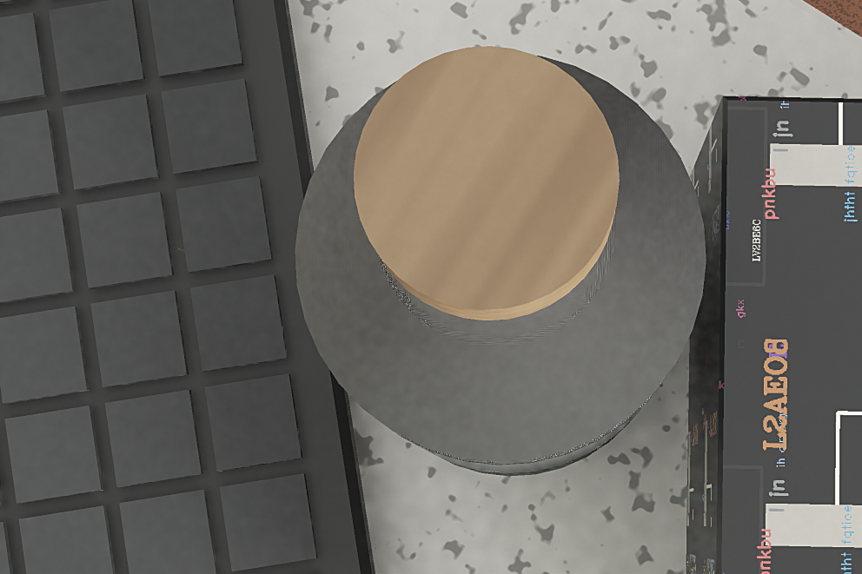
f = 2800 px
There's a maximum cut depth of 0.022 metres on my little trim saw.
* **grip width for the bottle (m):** 0.059
